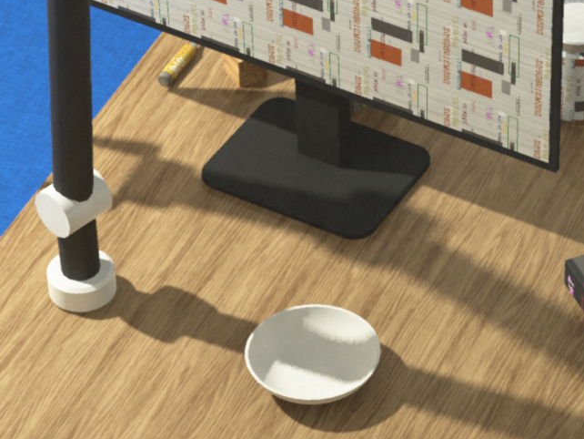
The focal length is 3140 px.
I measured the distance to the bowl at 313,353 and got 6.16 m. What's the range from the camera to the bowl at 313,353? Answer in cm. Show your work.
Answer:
Depth = 616.0 cm (your figure)
No estimate is needed, so the answer is 616.0 cm.
